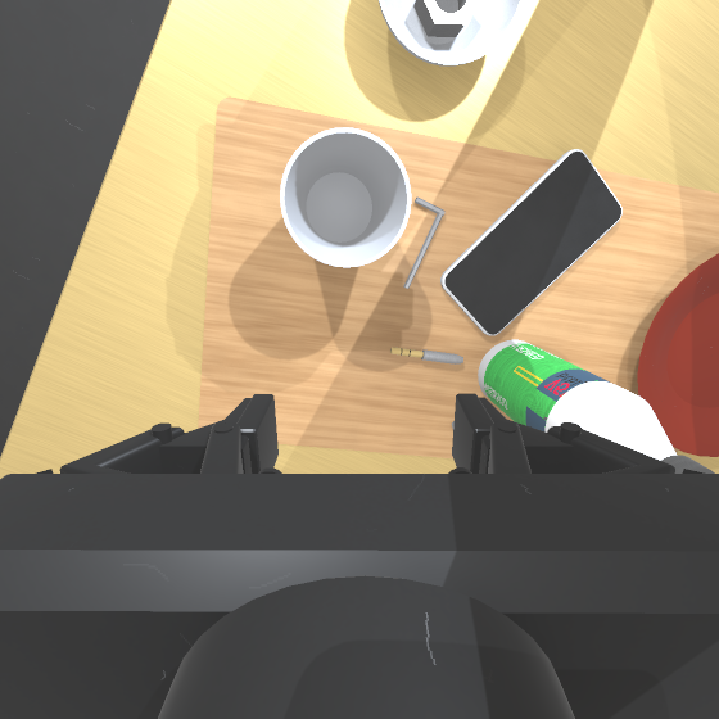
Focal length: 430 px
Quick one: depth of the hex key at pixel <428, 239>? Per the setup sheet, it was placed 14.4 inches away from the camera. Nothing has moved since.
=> 14.4 inches, going by the figure you gave.
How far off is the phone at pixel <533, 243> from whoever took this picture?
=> The depth is 14.7 inches.
